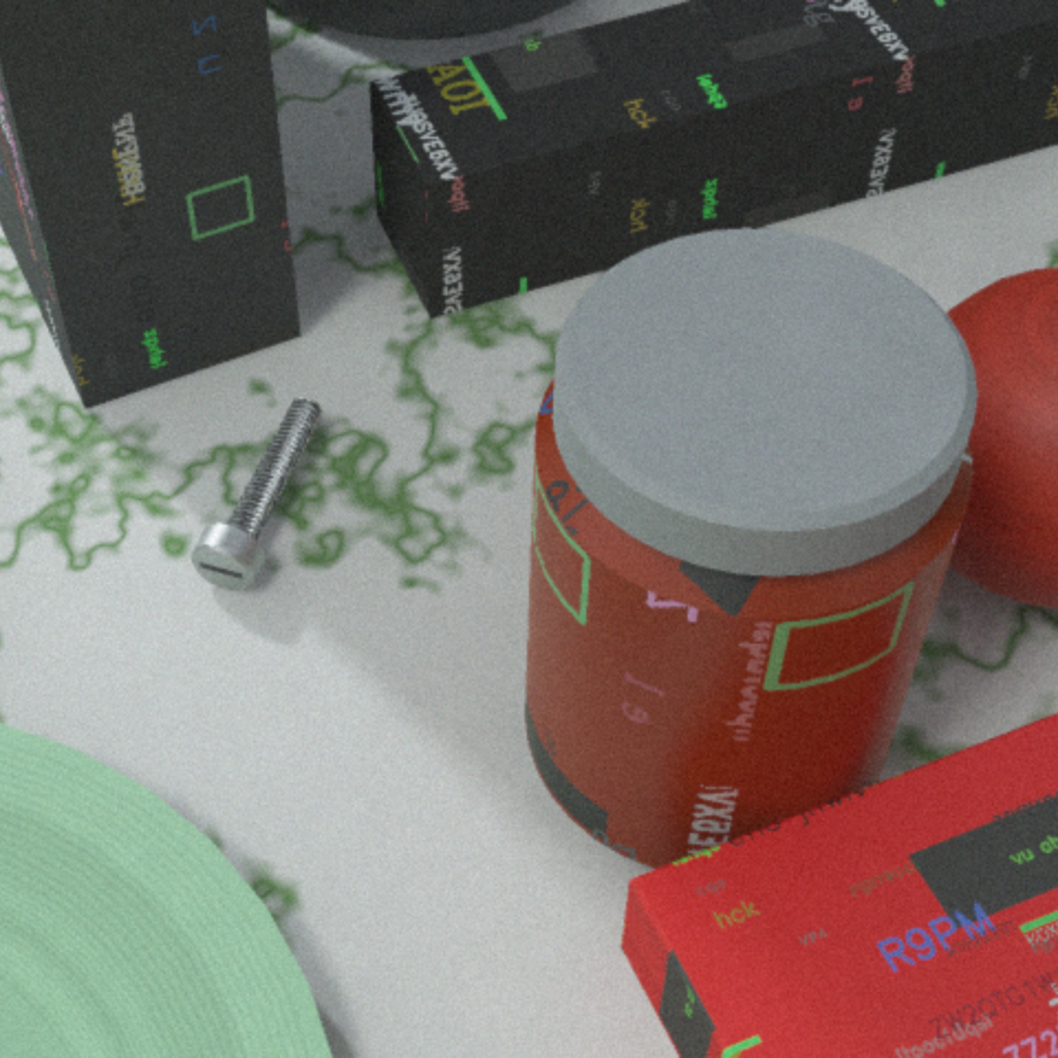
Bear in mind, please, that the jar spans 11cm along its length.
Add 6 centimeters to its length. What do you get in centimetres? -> 17 centimeters
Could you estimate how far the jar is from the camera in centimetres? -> 27.9 centimeters
